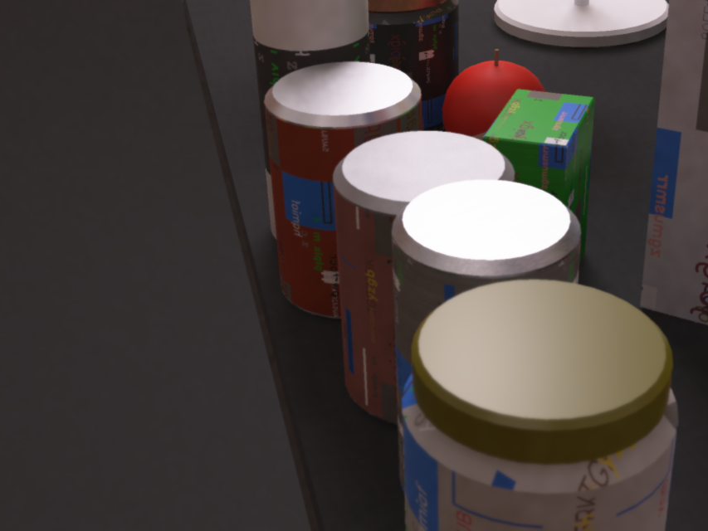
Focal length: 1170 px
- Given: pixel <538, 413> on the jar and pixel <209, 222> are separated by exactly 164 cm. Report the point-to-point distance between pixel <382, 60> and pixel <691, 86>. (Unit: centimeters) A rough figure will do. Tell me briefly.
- It comes to 19 cm.
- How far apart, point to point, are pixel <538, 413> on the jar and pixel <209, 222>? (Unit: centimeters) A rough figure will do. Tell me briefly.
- Straight line: 164 cm.
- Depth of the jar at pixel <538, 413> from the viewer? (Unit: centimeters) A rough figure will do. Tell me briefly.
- The depth is 22 cm.
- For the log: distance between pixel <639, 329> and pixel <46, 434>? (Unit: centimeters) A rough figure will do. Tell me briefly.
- 124 cm
